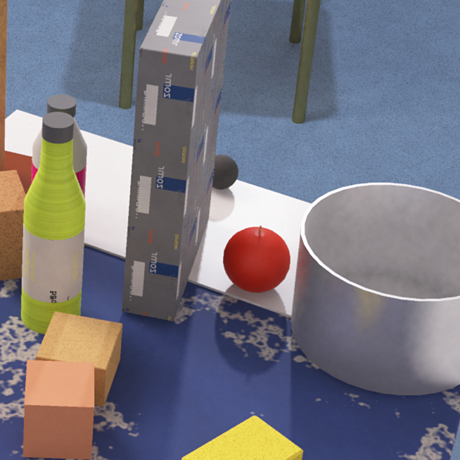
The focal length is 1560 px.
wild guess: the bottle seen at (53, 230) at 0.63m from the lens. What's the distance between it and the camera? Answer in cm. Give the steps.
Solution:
Real size: about 5.9 cm
Opposite edges: (23, 222), (84, 224)
Size in pixels = sqrt((84 - 23)^2 + (224 - 222)^2) = 61 px
Distance = focal length * real size / size in pixels = 1560 * 5.9 / 61 = 150.9 cm
